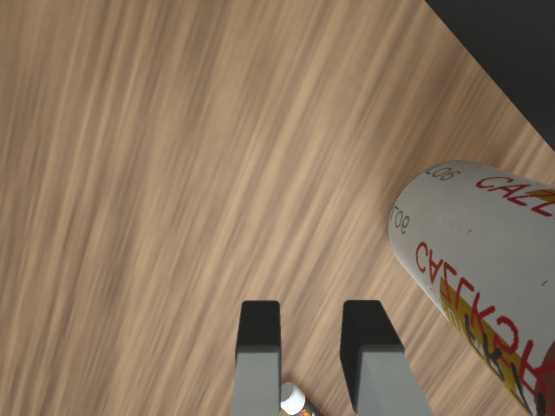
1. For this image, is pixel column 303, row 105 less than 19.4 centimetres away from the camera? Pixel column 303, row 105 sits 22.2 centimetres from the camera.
No
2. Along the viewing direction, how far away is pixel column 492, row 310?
13.5 centimetres
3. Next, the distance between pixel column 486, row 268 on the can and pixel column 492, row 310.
1.8 centimetres
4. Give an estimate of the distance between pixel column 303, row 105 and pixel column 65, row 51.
14.7 centimetres
